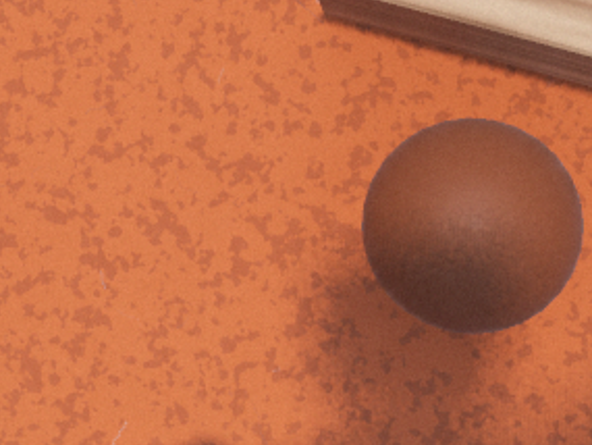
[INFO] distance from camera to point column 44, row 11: 24.4 centimeters
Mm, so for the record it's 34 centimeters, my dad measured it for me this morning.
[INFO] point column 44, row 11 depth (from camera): 34 centimeters
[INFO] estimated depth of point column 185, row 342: 33.3 centimeters
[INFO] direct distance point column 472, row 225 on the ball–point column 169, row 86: 11.9 centimeters
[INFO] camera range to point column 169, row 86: 33.5 centimeters
